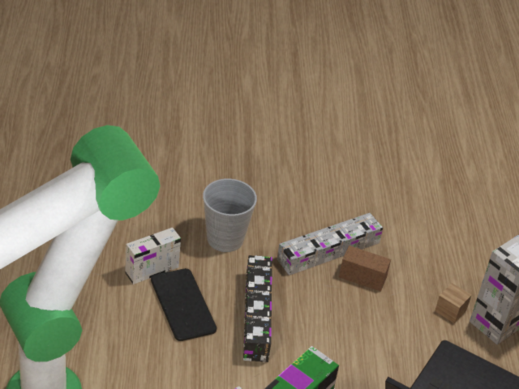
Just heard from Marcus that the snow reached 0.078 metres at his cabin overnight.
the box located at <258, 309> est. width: 0.04 metres
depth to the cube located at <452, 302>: 1.94 metres
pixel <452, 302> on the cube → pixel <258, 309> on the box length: 0.32 metres
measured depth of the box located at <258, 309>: 1.88 metres
